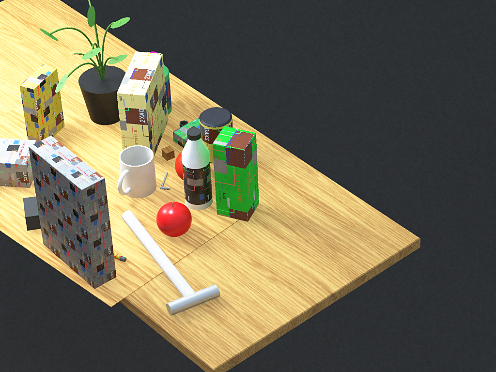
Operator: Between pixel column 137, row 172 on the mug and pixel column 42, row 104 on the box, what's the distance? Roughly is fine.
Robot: roughly 31 centimetres
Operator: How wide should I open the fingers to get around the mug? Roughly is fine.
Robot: roughly 8 centimetres
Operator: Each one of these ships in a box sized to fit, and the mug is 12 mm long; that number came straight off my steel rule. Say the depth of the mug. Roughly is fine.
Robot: roughly 362 centimetres
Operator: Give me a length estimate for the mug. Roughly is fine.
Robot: It looks closer to 12 centimetres, so I'd double-check that 12 mm.
